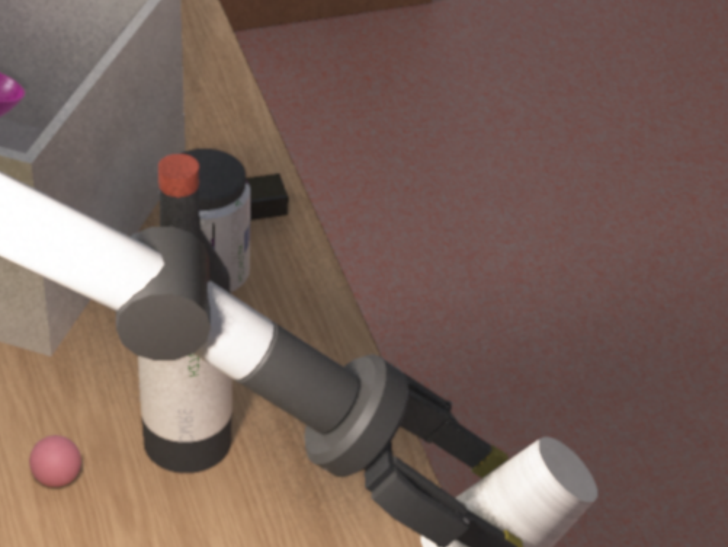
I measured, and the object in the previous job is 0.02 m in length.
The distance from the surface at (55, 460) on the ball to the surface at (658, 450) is 1.428 m.
